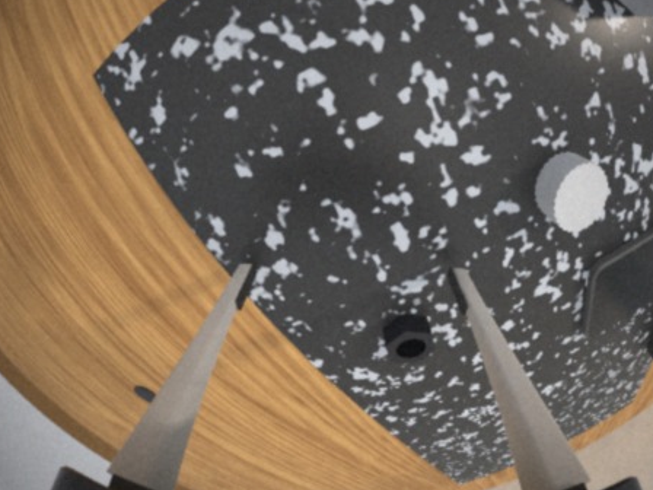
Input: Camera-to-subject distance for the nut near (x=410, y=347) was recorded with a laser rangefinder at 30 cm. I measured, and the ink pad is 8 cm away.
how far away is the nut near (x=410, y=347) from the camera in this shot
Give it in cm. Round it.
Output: 30 cm.
